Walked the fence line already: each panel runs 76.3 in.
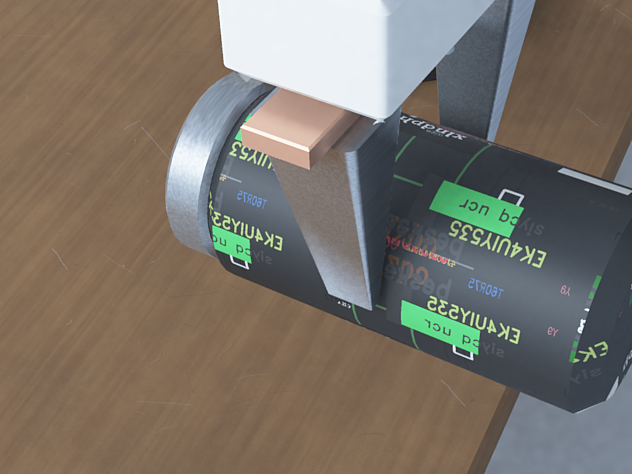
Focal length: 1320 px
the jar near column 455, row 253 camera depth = 13.4 in
